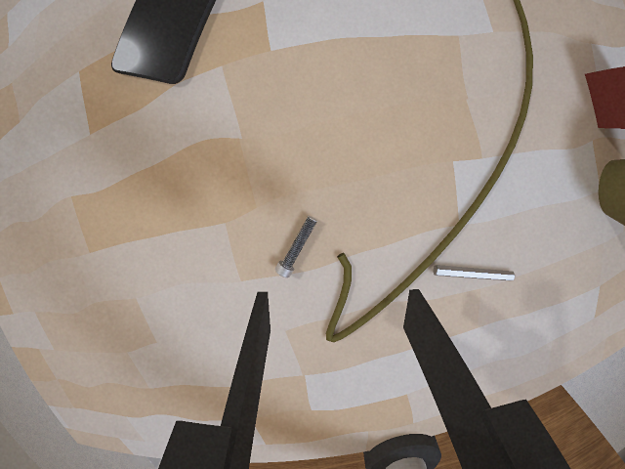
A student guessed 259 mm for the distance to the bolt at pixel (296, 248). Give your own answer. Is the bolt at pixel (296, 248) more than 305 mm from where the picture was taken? no
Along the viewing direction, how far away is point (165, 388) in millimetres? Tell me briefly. Seen from the camera, point (165, 388) lies at a depth of 265 mm.
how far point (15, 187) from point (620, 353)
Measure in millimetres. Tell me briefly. Measured point to point, point (15, 187) and point (620, 353) are 3179 mm apart.
